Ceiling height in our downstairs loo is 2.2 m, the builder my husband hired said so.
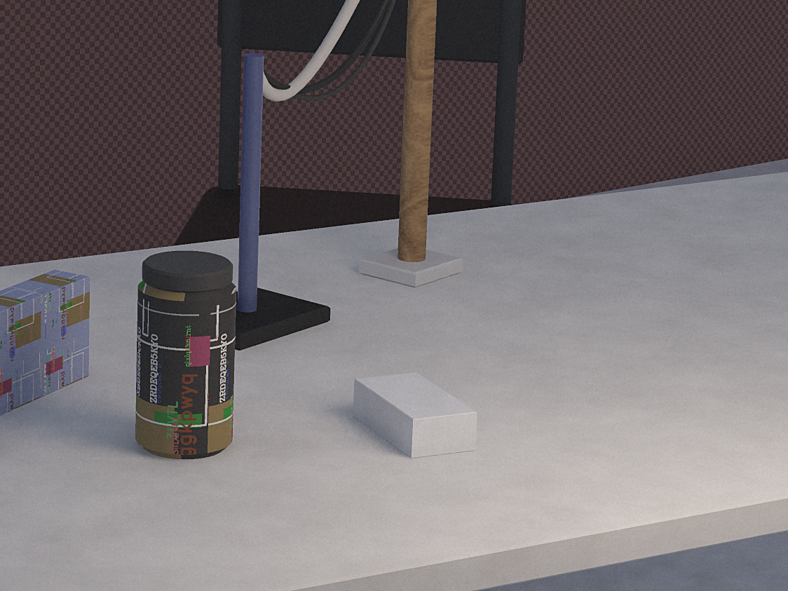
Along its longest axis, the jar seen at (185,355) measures 0.16 m.
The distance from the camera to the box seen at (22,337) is 2.48 m.
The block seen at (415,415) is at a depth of 2.4 m.
